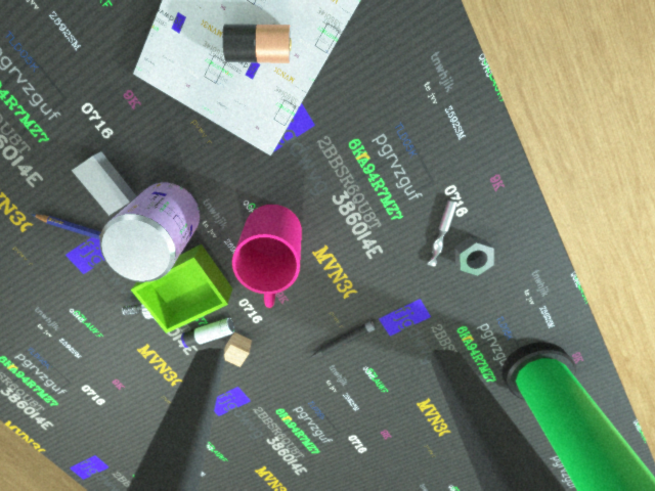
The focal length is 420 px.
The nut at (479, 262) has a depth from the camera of 53 centimeters.
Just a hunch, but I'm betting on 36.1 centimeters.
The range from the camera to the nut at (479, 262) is 53 centimeters.
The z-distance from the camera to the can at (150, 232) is 39 centimeters.
